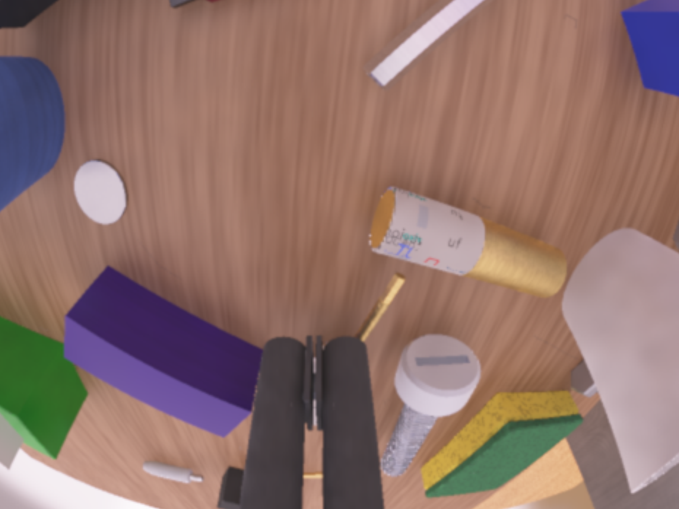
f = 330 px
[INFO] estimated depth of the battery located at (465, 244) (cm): 8
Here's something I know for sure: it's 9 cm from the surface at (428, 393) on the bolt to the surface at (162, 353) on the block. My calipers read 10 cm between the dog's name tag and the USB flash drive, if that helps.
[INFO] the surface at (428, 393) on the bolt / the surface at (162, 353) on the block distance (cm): 9
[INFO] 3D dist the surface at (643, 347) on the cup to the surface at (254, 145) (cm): 13
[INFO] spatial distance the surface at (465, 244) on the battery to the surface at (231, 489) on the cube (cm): 22
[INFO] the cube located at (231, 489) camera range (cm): 18
